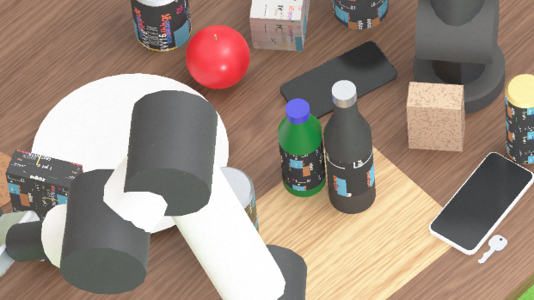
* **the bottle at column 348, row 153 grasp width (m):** 0.06
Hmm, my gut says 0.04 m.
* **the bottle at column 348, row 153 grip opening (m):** 0.06
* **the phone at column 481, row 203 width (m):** 0.07
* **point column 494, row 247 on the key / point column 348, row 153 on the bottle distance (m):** 0.23
